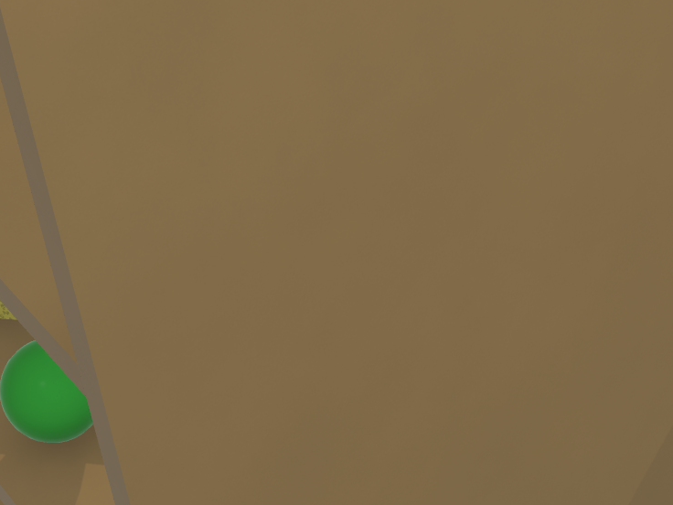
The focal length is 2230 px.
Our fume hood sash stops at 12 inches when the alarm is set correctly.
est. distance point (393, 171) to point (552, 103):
2.4 inches
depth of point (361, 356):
27.4 inches
